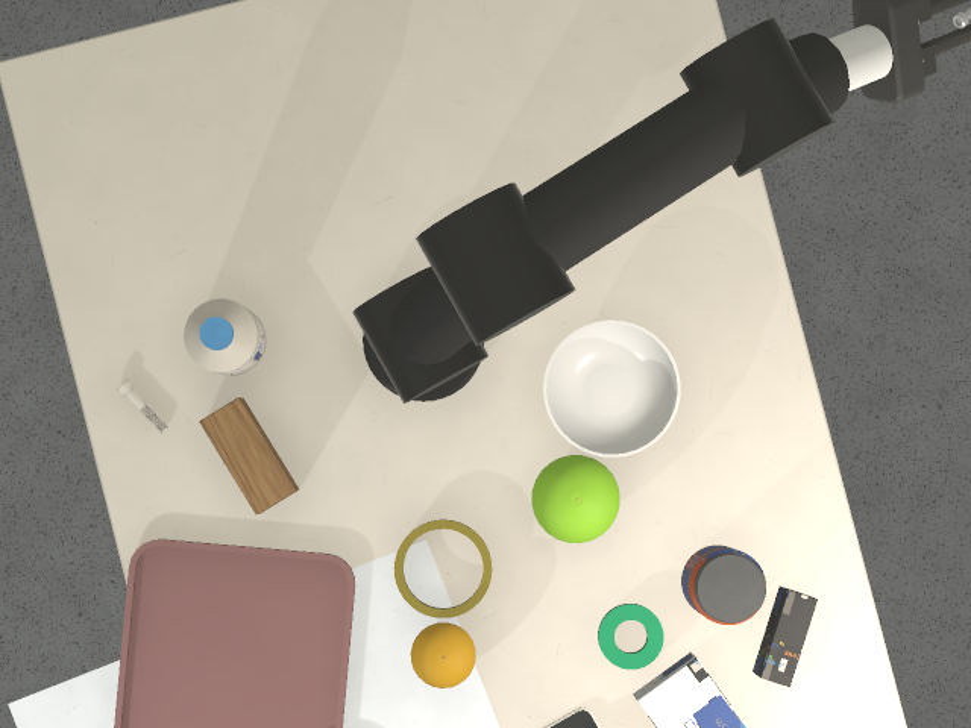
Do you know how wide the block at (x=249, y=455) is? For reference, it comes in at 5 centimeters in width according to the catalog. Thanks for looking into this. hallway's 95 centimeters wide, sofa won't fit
5 centimeters.
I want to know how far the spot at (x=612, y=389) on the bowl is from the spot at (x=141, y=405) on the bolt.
49 centimeters.
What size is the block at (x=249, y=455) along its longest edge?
11 centimeters.
